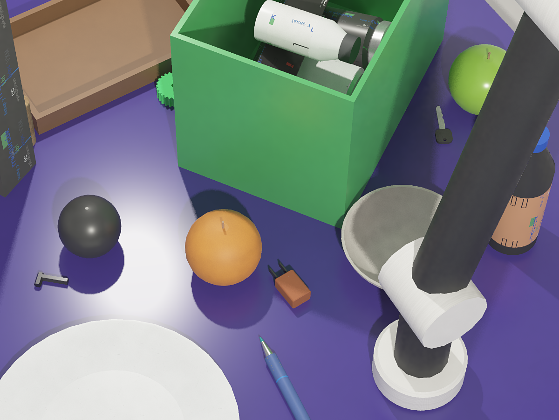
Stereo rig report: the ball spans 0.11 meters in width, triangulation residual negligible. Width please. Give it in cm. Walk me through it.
True span ≈ 11.0 cm, as given
There's nothing to calculate: the width is 11.0 cm.
